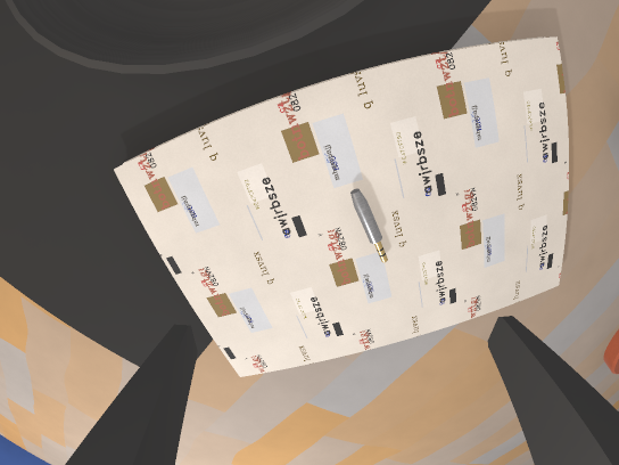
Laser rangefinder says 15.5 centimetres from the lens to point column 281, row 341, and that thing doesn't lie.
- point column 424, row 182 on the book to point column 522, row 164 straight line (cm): 4.4
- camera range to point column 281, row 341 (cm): 15.5
